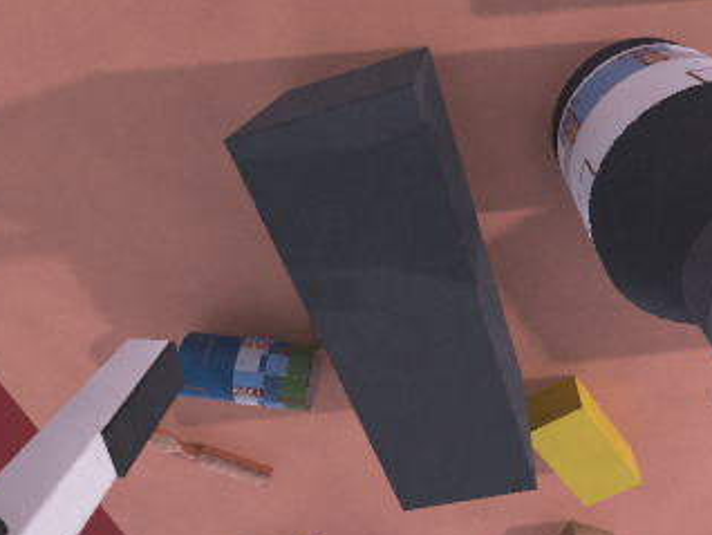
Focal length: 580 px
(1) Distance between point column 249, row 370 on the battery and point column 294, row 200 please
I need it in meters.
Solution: 0.095
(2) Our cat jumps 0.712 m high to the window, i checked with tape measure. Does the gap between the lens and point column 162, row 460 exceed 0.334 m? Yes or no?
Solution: no
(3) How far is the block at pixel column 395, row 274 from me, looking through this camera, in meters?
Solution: 0.151
